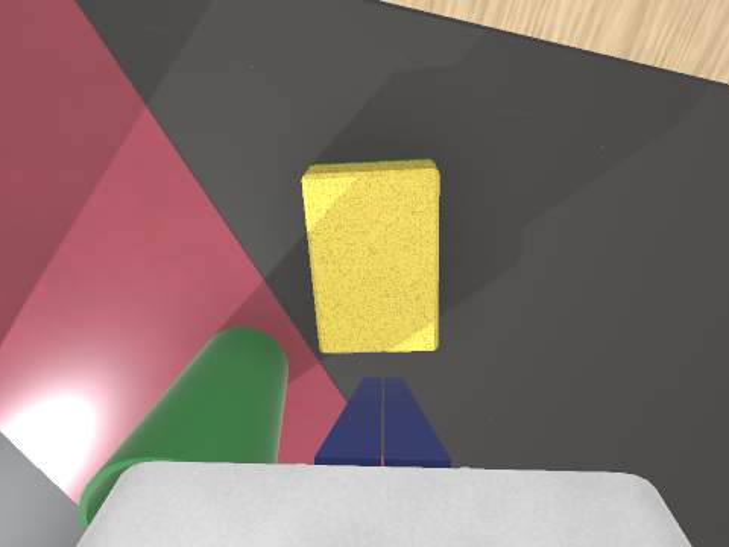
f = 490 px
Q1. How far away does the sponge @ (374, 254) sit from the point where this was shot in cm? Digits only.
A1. 23.5

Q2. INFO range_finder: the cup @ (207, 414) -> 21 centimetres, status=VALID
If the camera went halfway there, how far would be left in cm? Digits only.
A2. 10.5

